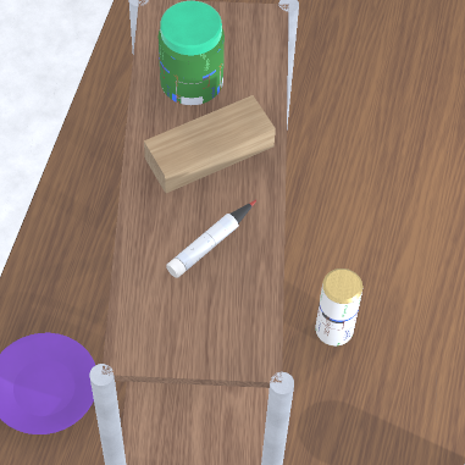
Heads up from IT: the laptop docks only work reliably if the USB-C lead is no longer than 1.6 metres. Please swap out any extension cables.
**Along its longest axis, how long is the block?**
0.13 metres

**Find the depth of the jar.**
1.27 metres

